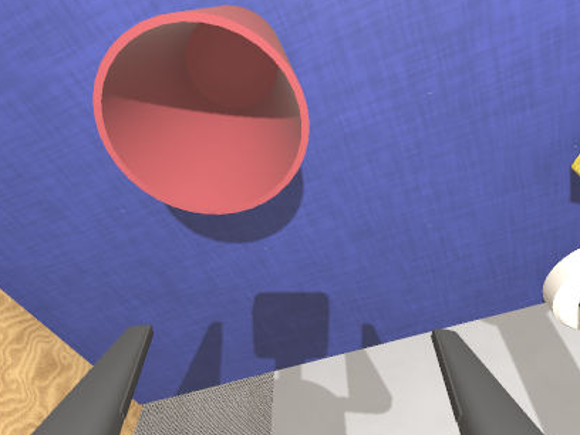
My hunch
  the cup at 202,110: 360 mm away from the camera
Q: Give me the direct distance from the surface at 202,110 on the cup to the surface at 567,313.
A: The distance is about 326 mm.
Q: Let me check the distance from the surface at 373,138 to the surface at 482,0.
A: The distance is about 94 mm.
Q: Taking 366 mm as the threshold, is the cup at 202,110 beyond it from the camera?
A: No.
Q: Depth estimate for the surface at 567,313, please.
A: That's 333 mm.
